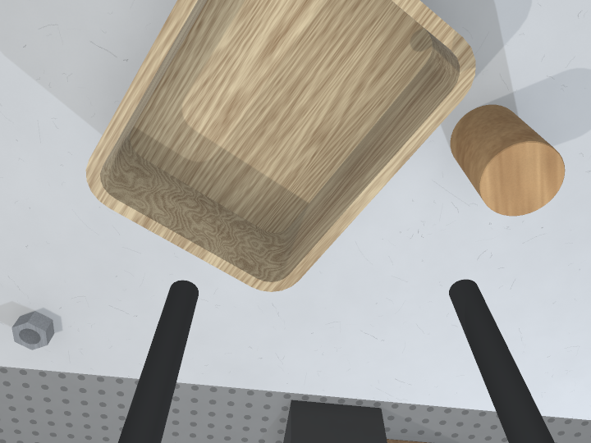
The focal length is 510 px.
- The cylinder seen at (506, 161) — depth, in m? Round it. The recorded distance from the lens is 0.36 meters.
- 0.36 meters
